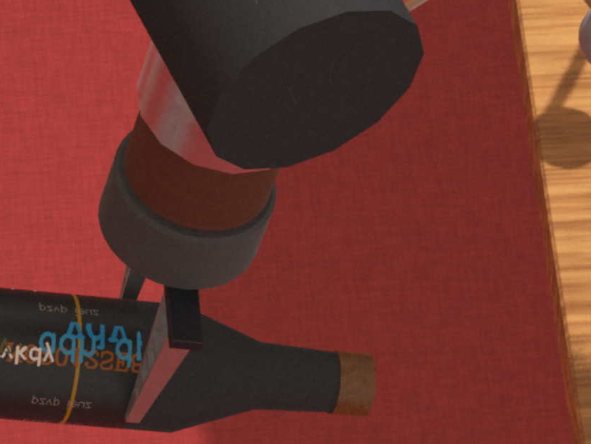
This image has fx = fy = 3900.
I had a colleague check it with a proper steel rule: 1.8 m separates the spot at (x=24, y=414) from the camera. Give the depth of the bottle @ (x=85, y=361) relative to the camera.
1.79 m.
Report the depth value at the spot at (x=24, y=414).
1.8 m.
